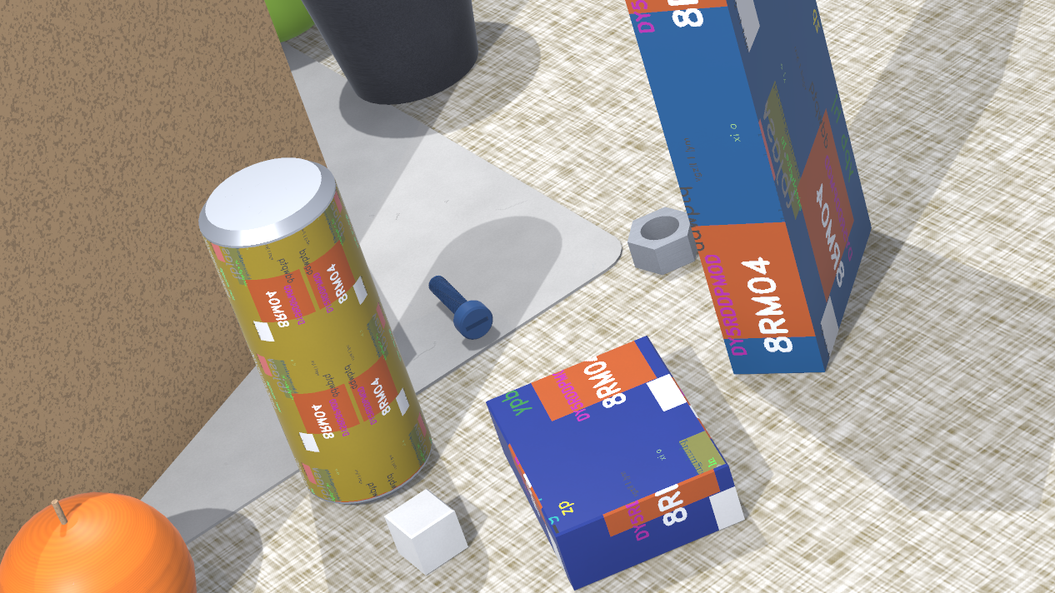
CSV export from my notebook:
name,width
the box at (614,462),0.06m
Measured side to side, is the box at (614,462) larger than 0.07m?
No.
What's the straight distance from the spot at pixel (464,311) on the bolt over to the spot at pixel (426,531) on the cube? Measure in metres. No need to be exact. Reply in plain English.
Going straight from the spot at pixel (464,311) on the bolt to the spot at pixel (426,531) on the cube covers 0.12m.
